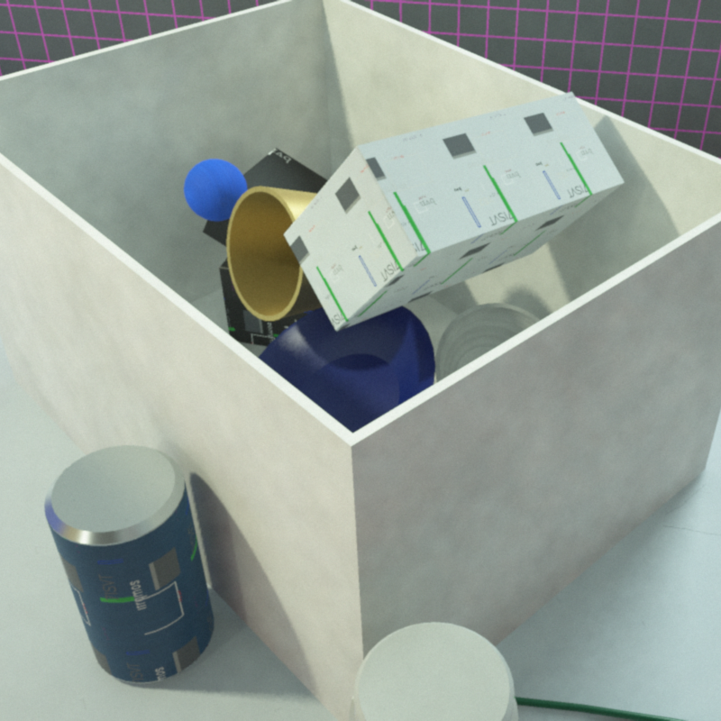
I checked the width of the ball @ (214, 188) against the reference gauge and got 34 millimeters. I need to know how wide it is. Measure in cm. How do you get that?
True span ≈ 3.4 cm, as given
There's nothing to calculate: the width is 3.4 cm.
